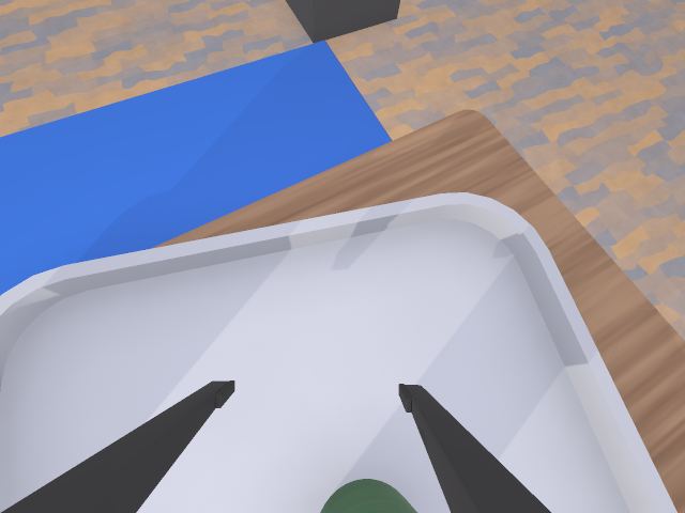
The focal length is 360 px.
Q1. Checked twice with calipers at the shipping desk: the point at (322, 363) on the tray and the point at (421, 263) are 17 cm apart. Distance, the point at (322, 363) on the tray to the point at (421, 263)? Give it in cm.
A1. 17 cm

